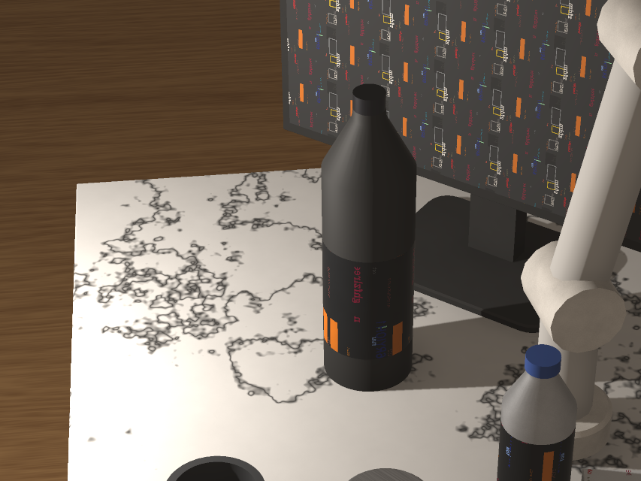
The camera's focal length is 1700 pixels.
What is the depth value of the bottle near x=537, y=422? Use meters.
1.43m.
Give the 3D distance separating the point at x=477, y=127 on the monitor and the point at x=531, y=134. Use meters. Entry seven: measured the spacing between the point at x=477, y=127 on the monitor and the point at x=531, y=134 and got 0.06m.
0.06m.
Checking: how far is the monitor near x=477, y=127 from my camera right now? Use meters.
1.66m.
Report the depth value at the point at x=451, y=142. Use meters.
1.69m.
